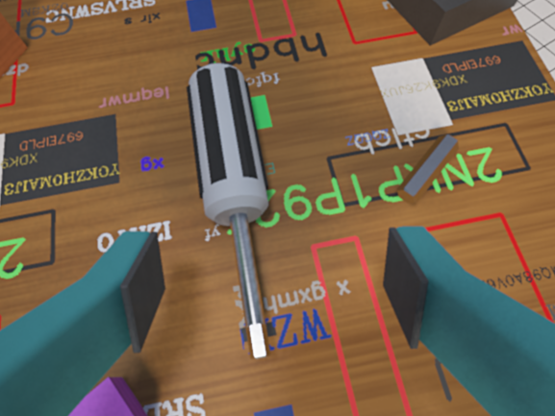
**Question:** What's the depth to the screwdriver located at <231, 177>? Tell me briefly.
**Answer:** The camera is 5.5 inches from the screwdriver located at <231, 177>.

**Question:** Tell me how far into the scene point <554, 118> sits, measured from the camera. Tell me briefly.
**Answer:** The camera is 7 inches from point <554, 118>.

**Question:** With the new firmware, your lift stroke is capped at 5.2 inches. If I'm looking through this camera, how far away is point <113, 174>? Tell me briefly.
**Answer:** 6.7 inches.

